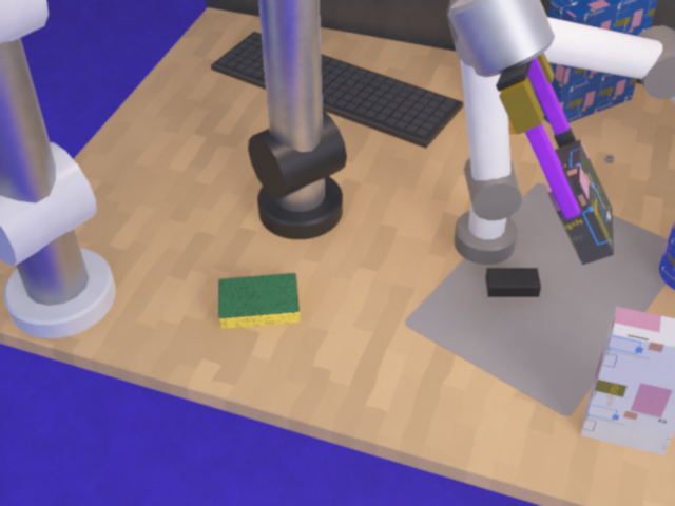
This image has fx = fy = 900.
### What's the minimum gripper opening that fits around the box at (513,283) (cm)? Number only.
3.9

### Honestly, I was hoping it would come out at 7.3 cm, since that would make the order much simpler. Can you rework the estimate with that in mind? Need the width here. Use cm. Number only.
3.9

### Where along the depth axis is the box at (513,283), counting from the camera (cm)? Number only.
119.2

